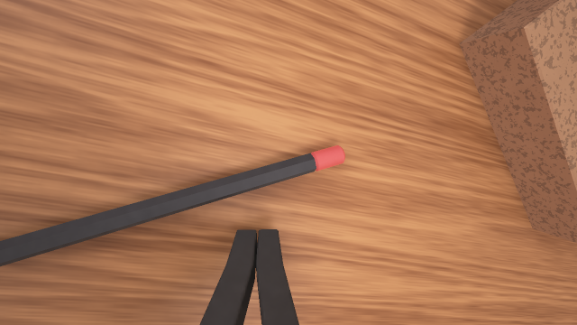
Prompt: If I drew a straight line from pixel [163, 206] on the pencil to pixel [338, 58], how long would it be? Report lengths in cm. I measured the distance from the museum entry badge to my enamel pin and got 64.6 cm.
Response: about 9.2 cm

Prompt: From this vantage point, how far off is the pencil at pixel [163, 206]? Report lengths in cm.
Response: about 11.4 cm

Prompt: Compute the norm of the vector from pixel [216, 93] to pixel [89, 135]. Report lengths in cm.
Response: about 4.7 cm

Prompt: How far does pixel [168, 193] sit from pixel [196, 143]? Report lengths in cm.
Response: about 2.2 cm

